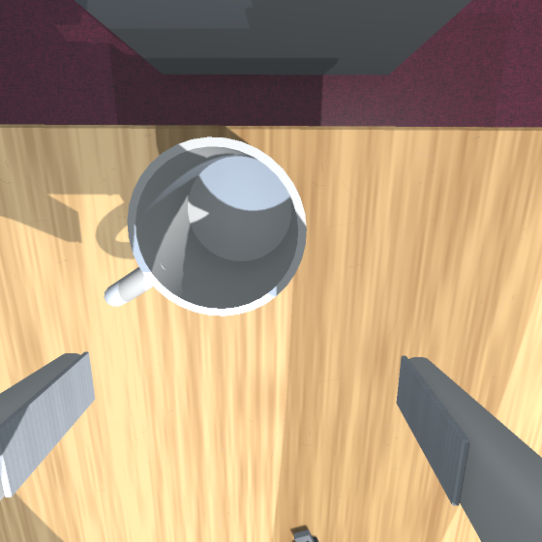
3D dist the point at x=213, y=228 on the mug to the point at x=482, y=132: 156 mm
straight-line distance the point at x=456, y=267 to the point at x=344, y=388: 105 mm
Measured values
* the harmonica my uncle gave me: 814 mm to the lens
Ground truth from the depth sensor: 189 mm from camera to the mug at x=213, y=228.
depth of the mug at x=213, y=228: 189 mm
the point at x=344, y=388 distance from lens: 219 mm
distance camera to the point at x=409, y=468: 235 mm
